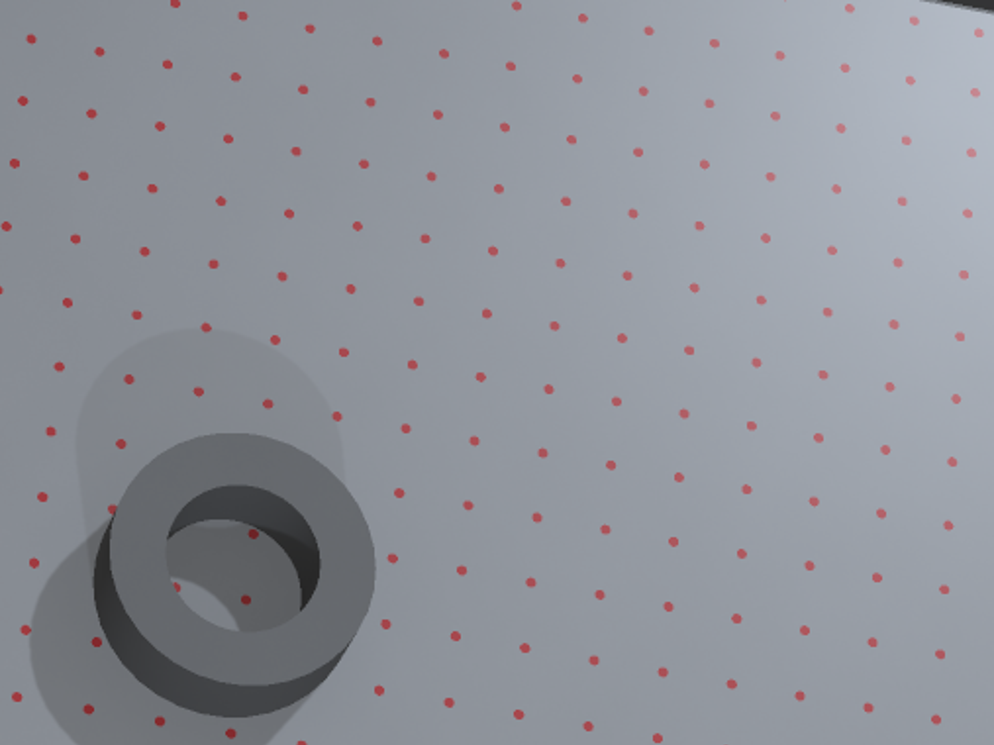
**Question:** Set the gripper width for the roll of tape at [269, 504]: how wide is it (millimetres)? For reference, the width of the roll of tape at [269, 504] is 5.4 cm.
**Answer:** 54 mm

